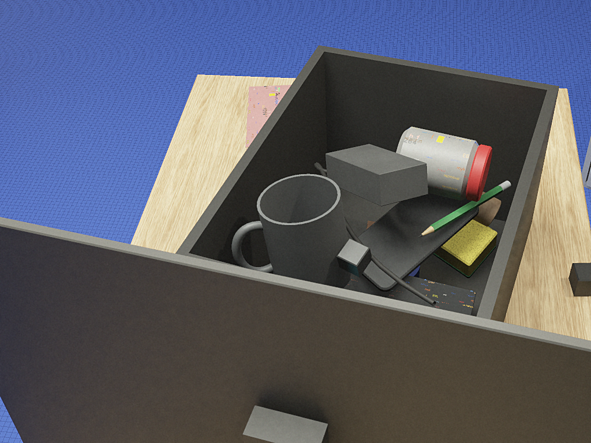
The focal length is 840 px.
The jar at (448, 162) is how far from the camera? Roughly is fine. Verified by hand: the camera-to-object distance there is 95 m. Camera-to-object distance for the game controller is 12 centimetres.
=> I think there's been a mix-up: it looks like 95 centimetres, not 95 m.
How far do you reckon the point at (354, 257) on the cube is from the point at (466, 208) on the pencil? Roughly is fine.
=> 20 centimetres.
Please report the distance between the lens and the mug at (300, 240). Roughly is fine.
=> 83 centimetres.
